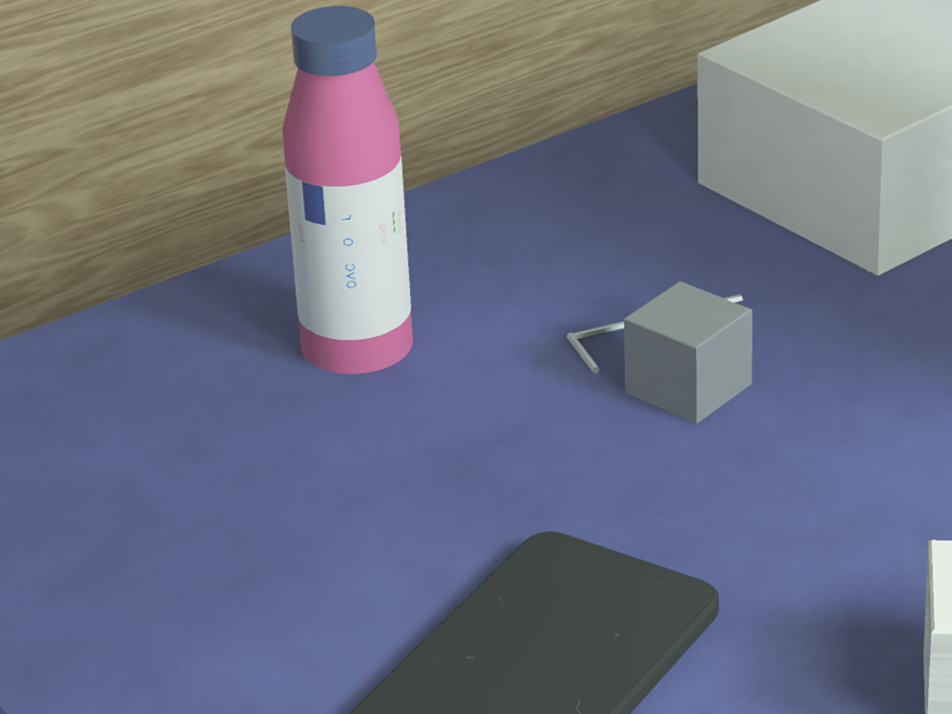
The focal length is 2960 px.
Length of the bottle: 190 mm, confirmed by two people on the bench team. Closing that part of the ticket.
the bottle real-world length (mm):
190
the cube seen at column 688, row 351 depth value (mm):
1434
